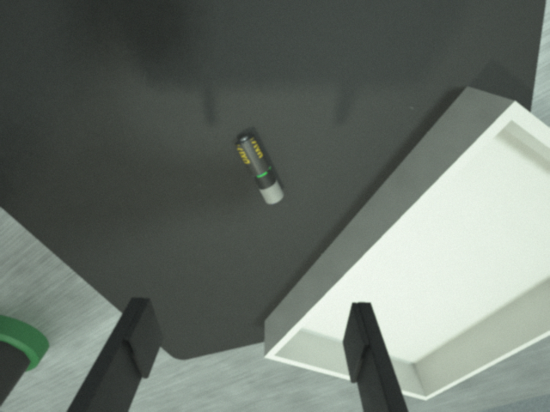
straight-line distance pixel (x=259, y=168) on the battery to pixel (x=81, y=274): 207 millimetres.
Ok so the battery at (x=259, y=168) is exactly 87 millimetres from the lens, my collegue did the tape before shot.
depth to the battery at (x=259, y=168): 87 millimetres.
